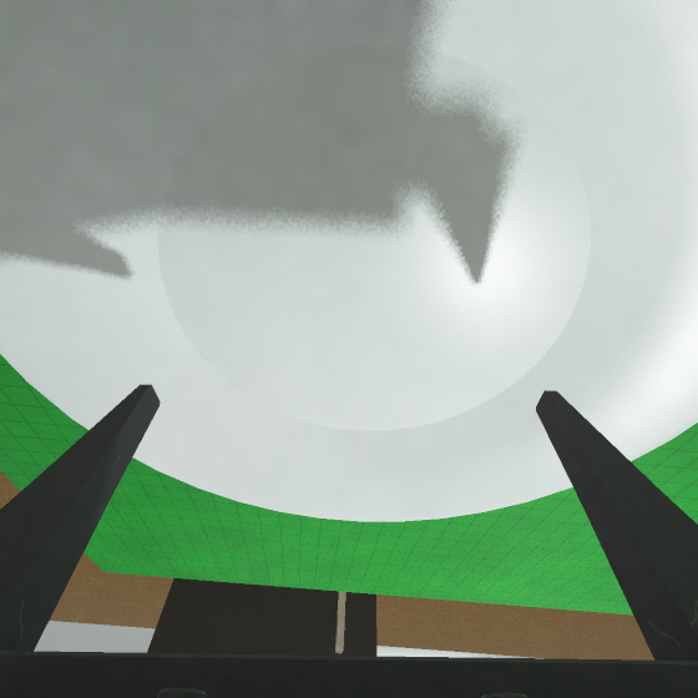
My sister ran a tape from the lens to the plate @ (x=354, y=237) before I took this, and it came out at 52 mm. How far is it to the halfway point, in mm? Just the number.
26

